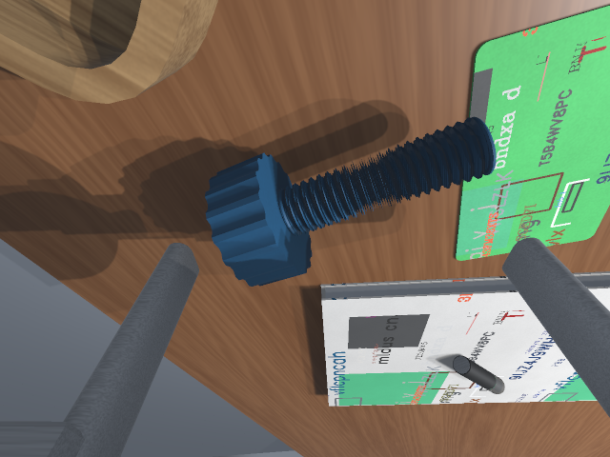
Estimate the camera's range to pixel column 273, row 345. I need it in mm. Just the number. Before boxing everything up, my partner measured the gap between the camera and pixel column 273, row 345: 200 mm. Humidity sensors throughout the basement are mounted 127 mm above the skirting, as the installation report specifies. 200
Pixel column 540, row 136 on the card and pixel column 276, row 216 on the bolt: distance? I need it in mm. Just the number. 98
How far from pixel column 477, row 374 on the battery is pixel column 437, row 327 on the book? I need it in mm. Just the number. 53
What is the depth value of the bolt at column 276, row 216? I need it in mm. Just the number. 85
